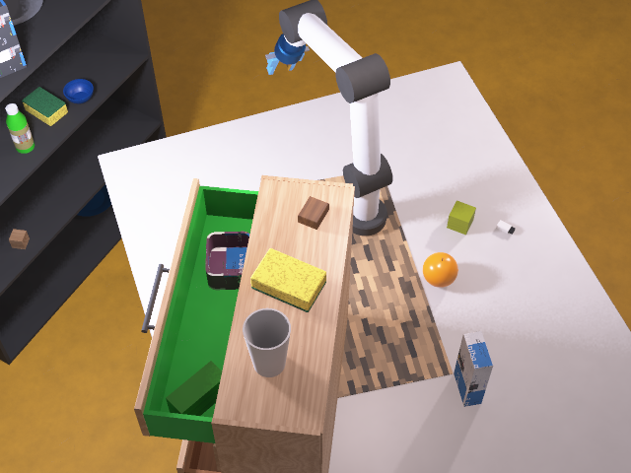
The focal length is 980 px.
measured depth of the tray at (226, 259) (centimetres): 189
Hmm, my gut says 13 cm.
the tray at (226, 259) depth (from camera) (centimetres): 189
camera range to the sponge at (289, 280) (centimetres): 169
